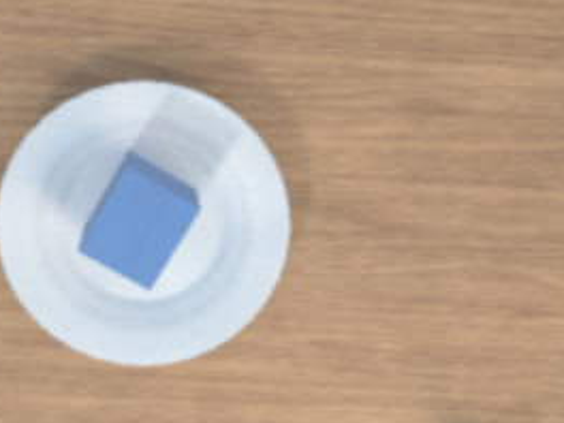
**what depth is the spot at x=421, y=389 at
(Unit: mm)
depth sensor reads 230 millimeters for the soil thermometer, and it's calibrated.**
466

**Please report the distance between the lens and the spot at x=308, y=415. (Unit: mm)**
460

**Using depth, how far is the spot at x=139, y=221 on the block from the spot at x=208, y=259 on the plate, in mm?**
61

